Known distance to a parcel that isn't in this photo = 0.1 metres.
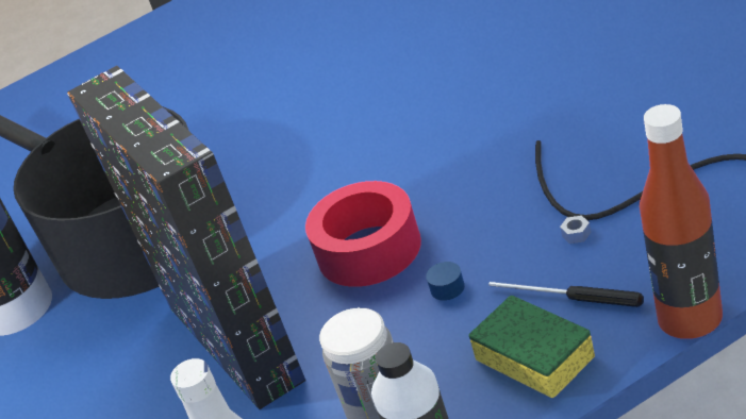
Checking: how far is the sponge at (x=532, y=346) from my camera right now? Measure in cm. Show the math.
Actual size: about 10.4 cm
Edges: (483, 320), (581, 369)
Size in the image = sqrt((581 - 483)^2 + (369 - 320)^2) = 110 px
Focal length: about 1430 px
Distance = focal length * actual size / size in the image = 1430 * 10.4 / 110 = 135.2 cm
